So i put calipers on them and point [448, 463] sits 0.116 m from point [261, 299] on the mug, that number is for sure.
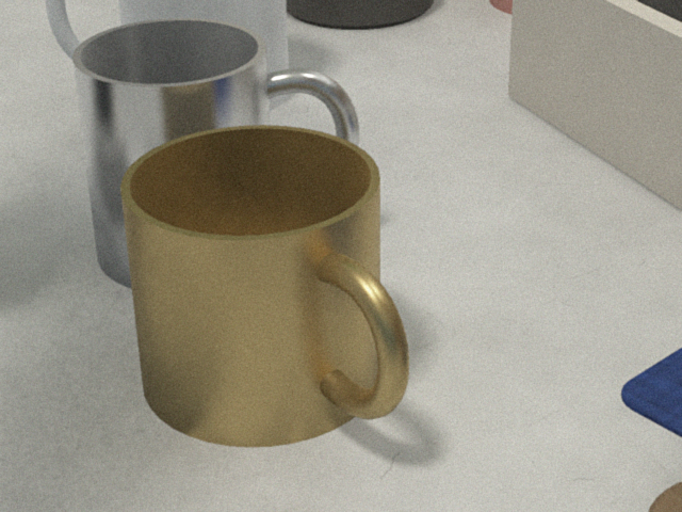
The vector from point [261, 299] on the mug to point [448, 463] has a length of 0.116 m.
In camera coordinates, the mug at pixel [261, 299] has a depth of 0.568 m.
